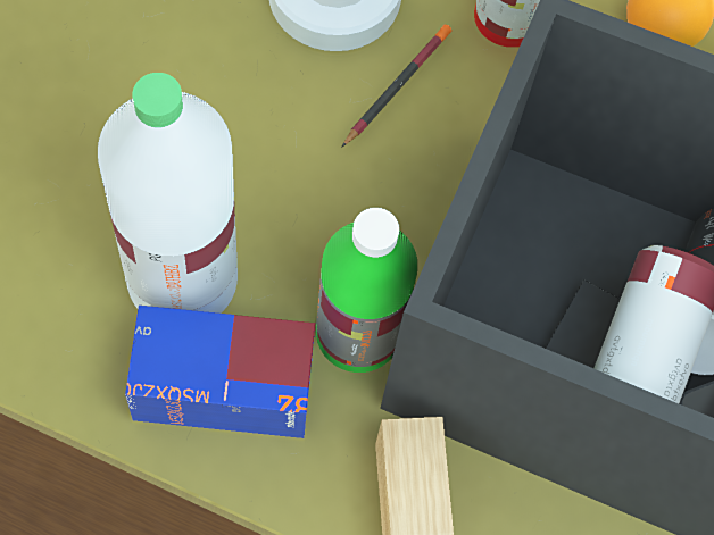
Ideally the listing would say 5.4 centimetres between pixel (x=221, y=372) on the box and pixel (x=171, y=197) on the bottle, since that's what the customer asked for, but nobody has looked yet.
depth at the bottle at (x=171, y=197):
98.8 centimetres
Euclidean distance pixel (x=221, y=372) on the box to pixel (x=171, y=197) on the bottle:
18.5 centimetres
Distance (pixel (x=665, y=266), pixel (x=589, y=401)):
13 centimetres
